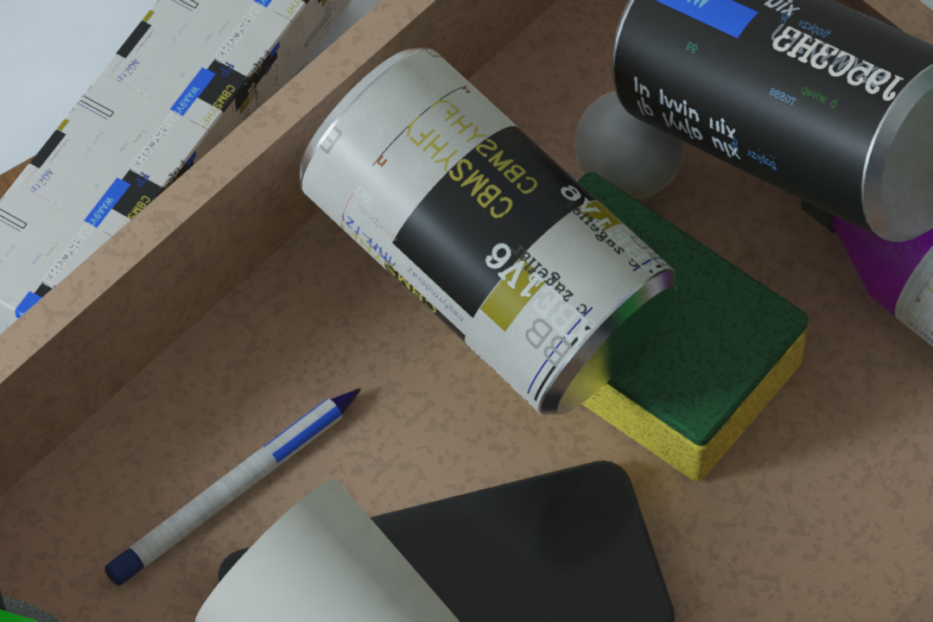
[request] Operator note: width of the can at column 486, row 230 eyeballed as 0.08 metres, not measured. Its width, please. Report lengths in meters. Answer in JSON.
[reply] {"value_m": 0.07}
